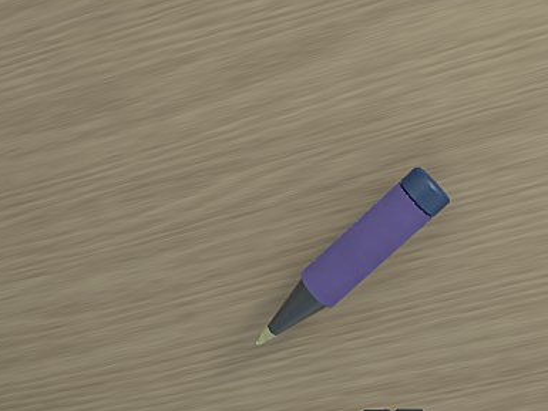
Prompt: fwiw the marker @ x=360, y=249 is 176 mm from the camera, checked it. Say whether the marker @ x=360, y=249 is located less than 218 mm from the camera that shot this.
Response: Yes.

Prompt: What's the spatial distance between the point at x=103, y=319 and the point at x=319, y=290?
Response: Approximately 77 mm.

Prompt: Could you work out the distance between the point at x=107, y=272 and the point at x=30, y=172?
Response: Approximately 40 mm.

